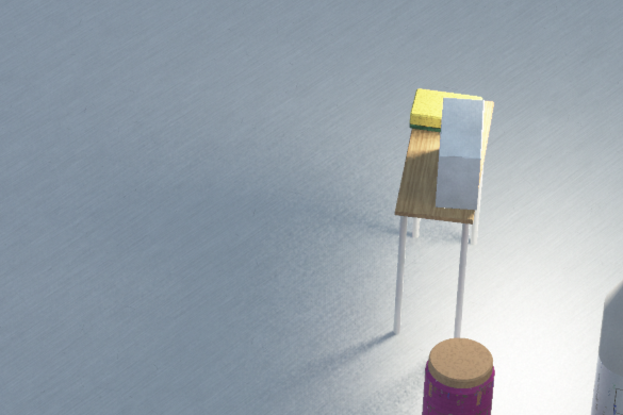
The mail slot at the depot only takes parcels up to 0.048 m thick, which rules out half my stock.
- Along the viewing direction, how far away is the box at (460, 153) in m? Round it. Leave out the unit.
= 3.8
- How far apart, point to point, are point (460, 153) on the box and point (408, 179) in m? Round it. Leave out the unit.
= 0.1
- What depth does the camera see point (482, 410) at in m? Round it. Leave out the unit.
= 3.8
